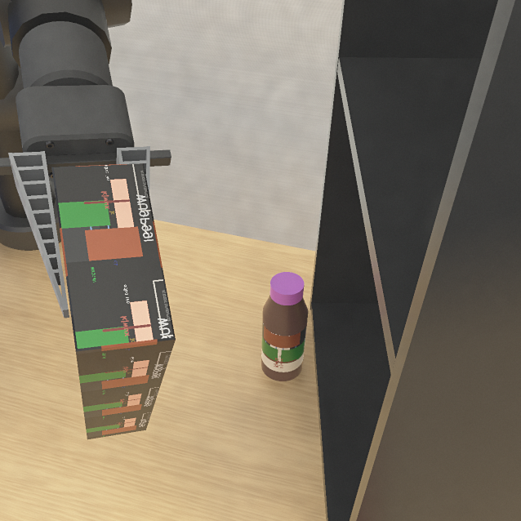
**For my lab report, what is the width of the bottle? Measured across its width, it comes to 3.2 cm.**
3.2 cm

